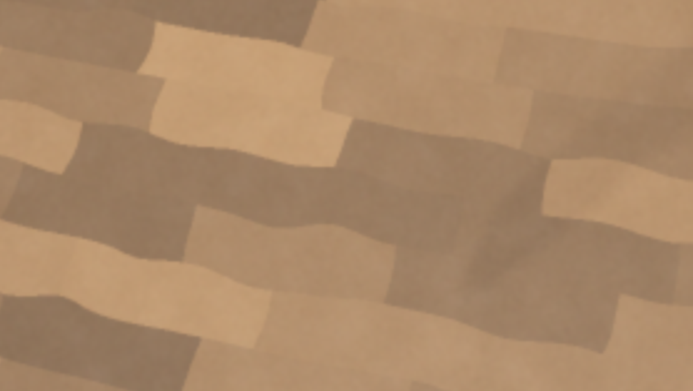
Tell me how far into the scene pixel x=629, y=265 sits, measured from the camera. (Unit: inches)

5.6 in

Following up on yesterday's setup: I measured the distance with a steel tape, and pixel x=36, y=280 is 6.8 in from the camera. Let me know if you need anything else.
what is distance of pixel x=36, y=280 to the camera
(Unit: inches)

6.8 in

